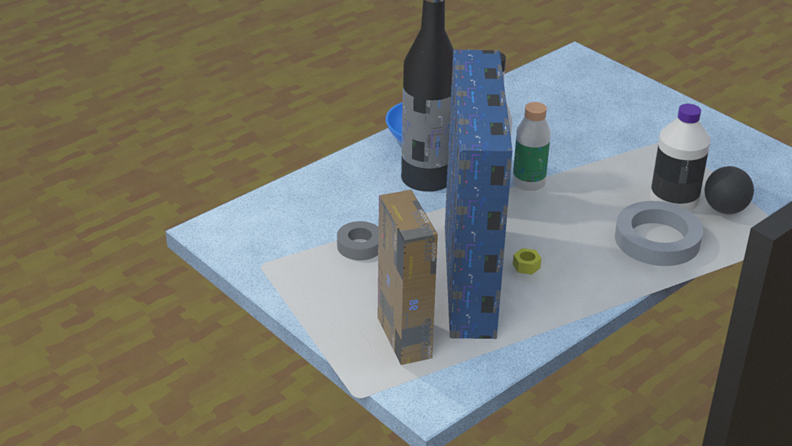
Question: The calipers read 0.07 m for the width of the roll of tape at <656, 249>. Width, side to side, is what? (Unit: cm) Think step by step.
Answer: Real size ≈ 7.0 cm (your figure)
There's nothing to calculate: the width is 7.0 cm.
